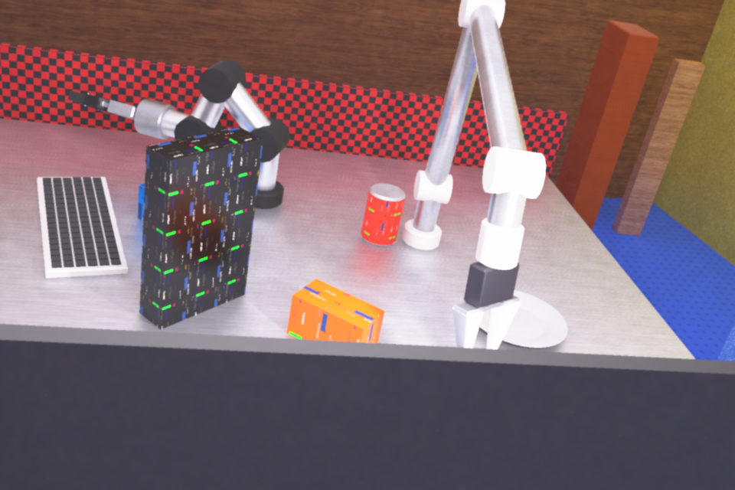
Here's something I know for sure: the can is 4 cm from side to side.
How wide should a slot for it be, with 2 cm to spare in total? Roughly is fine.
6 cm
